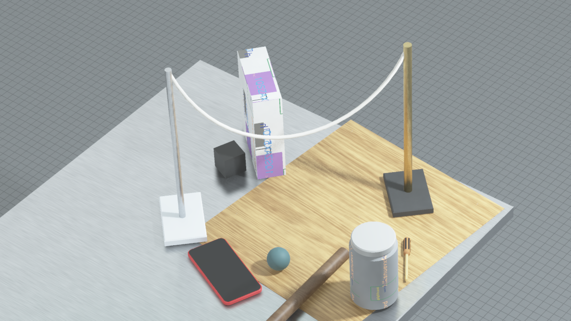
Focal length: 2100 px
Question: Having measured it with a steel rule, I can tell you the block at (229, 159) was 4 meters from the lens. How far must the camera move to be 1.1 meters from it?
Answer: 2.9 meters

